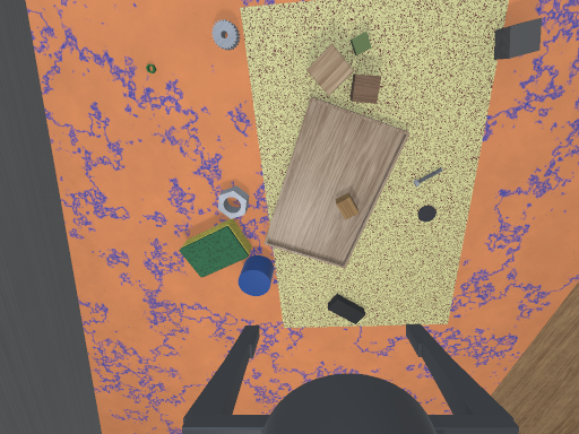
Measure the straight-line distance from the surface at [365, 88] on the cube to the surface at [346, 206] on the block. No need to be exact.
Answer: 0.15 metres or so.
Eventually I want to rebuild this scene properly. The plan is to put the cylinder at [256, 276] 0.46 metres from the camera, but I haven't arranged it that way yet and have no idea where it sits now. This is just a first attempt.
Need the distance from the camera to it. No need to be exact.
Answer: Its depth is about 0.45 metres.
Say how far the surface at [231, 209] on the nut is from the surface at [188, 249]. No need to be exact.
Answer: That's roughly 0.09 metres.
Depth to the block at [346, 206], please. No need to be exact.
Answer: 0.41 metres, roughly.
